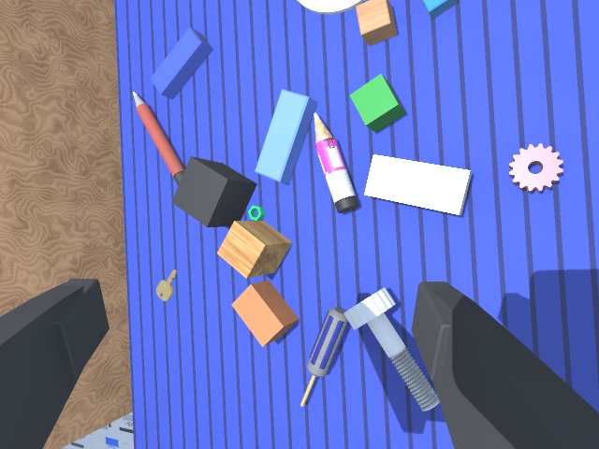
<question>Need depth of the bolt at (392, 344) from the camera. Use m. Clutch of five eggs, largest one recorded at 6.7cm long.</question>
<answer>0.304 m</answer>
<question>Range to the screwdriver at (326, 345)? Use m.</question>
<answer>0.337 m</answer>
